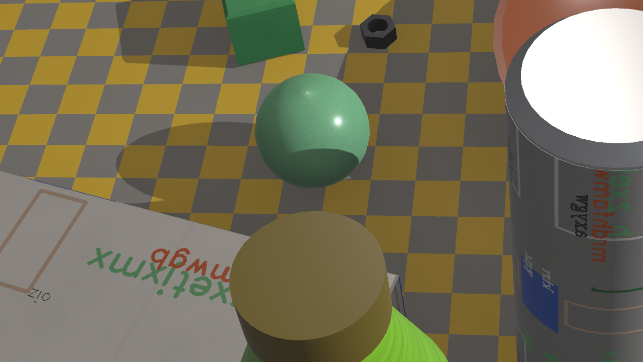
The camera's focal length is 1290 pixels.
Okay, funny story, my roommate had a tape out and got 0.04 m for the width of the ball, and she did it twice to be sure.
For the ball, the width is 0.04 m.
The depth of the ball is 0.44 m.
